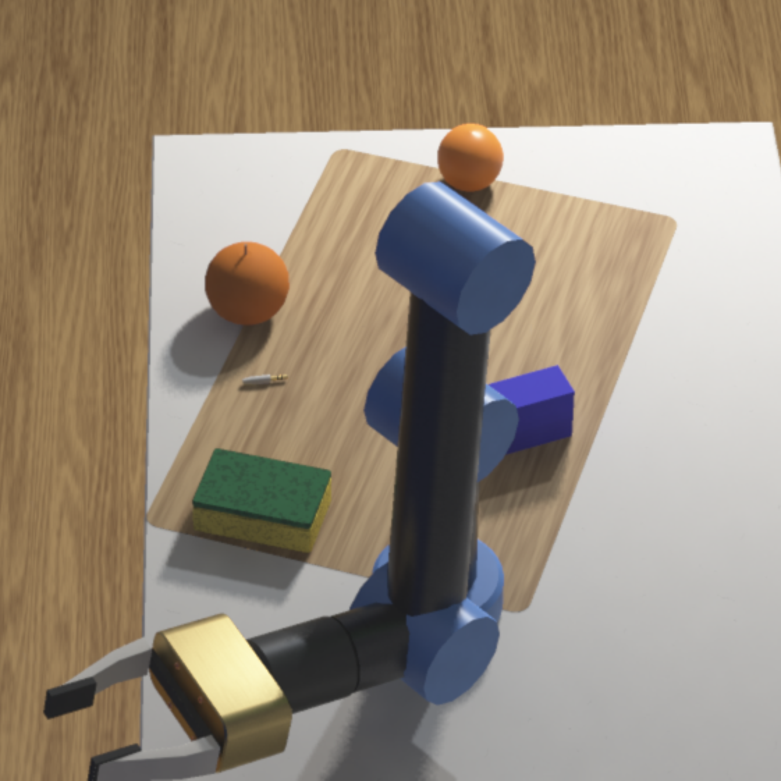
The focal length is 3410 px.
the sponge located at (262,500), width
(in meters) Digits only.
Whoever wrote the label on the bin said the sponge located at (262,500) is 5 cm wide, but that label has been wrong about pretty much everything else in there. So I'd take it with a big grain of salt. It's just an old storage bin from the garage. 0.07
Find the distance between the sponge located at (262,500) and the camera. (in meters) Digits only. 2.57
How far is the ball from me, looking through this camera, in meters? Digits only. 2.85
